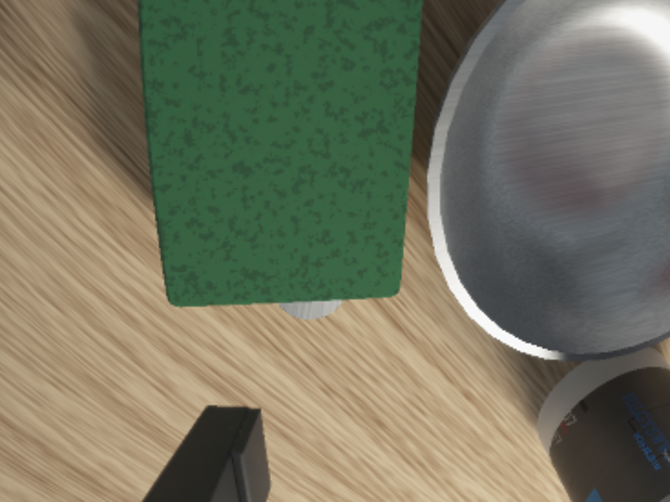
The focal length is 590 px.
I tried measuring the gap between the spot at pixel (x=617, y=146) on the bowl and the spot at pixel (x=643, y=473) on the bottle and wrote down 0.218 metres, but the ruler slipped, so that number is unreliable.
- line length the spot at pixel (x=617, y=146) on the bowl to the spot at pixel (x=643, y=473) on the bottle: 0.109 metres
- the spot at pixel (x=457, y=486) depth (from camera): 0.247 metres
